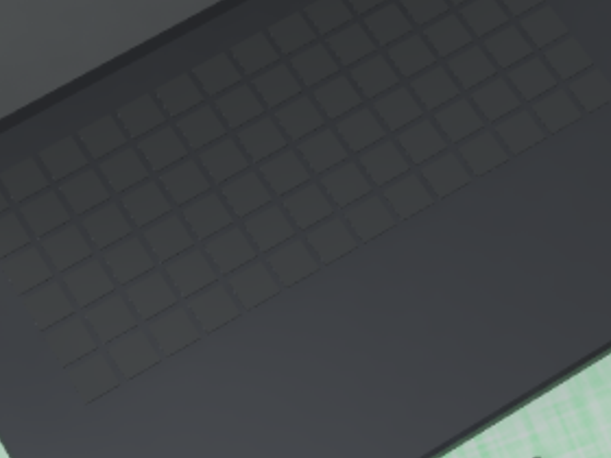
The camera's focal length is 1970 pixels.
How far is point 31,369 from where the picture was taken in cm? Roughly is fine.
81 cm
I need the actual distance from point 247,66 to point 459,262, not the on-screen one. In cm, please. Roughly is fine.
13 cm
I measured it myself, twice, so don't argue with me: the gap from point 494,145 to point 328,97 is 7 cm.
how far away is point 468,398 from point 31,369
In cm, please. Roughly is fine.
17 cm
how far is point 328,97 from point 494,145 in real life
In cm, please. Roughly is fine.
7 cm
